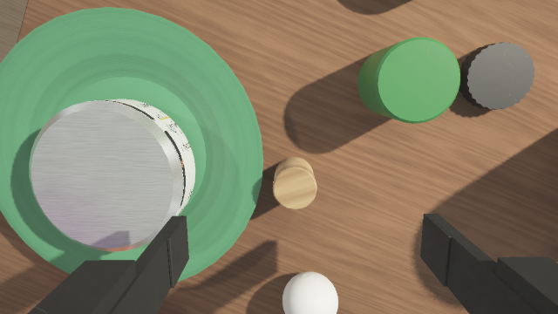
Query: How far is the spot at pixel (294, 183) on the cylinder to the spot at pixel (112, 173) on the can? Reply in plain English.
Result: It's about 9.8cm.
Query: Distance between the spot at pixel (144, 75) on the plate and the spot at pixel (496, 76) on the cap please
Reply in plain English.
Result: Roughly 20.4cm.
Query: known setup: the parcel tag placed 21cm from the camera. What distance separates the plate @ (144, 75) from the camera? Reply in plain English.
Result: The depth is 21.6cm.
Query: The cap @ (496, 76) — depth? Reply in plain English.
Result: Looks like 20.4cm.
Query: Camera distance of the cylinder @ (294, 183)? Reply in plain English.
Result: I'd estimate 20cm.
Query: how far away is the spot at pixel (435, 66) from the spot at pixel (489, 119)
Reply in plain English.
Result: Somewhere around 7.7cm.
